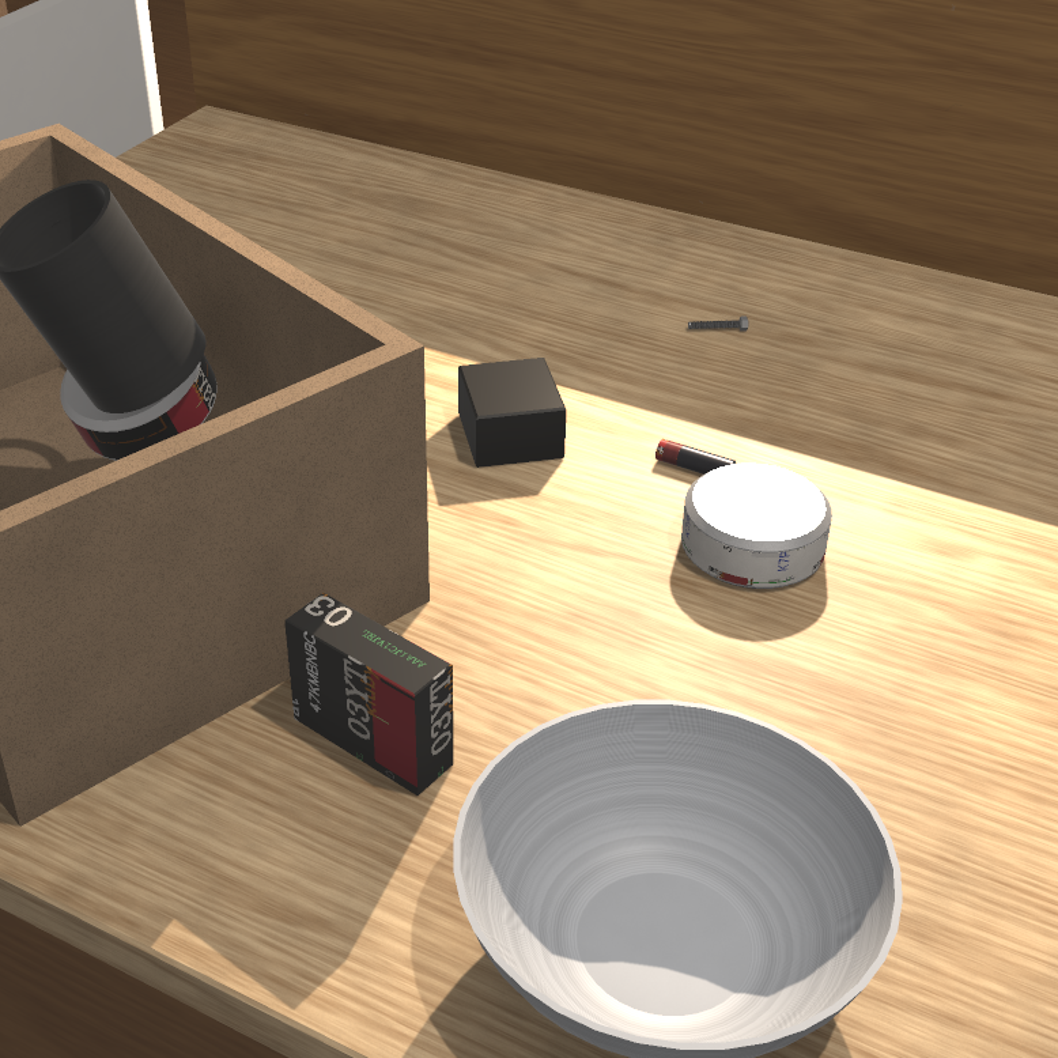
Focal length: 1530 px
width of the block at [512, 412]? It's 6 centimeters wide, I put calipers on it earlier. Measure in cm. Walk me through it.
True size = 6.0 cm (as stated)
So the width is 6.0 cm.
